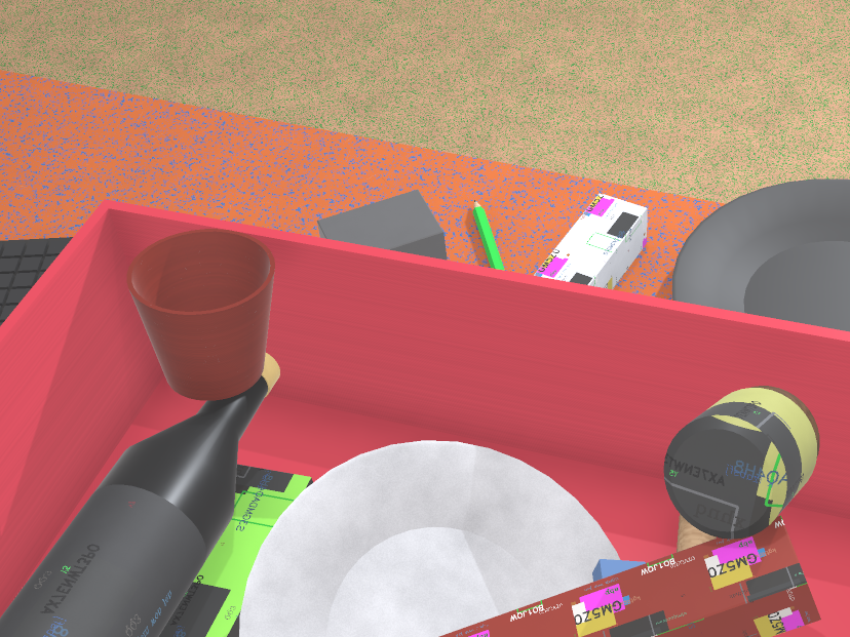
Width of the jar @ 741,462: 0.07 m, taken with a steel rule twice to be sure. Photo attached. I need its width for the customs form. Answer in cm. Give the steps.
Actual size ≈ 7.0 cm (as stated)
No estimate is needed, so the answer is 7.0 cm.
